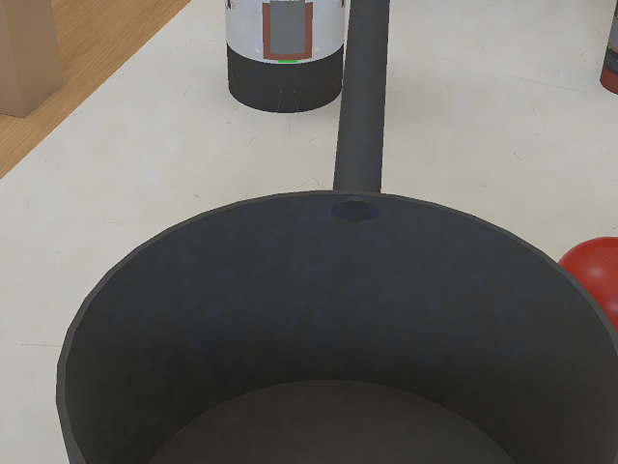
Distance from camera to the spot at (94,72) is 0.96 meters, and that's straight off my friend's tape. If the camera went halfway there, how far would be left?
That would be 0.48 meters.
